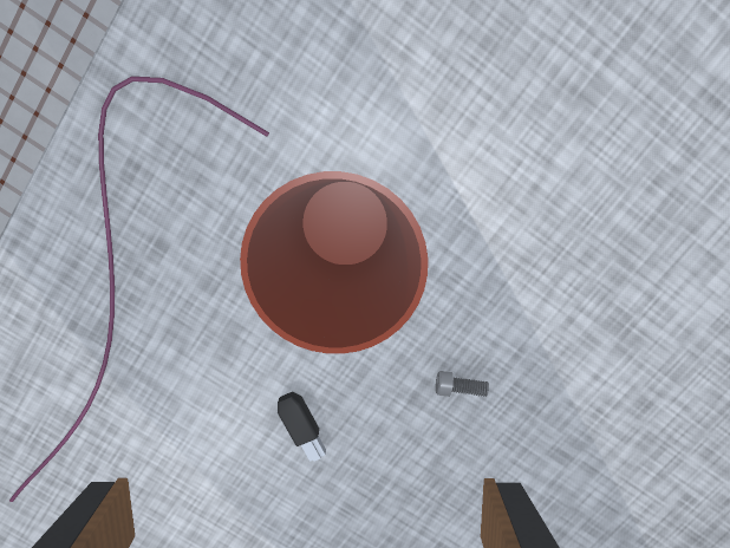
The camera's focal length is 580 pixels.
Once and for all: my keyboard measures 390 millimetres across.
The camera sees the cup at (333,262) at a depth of 353 millimetres.
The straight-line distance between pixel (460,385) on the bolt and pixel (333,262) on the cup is 111 millimetres.
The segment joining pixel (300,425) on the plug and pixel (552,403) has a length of 165 millimetres.
